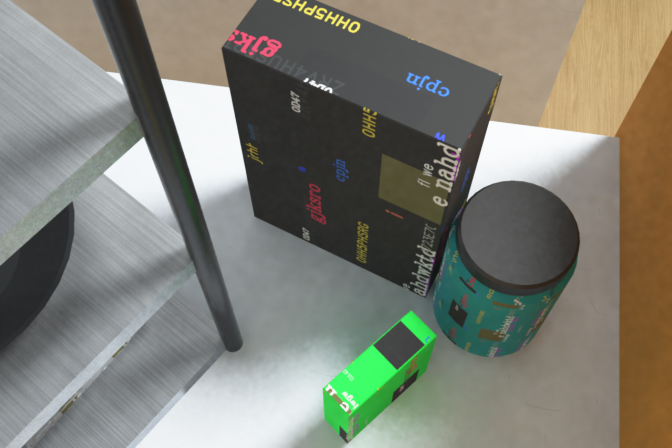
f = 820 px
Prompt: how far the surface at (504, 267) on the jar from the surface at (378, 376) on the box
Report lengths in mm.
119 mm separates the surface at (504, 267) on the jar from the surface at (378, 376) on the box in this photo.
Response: 119 mm

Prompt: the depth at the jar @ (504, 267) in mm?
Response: approximately 565 mm

